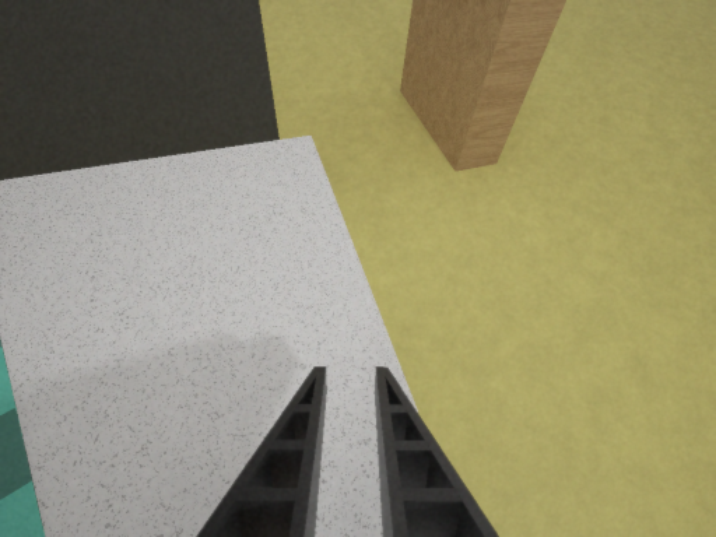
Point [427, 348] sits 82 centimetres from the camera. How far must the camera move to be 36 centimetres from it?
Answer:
46 centimetres
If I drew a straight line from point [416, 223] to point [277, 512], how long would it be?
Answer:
100.1 centimetres
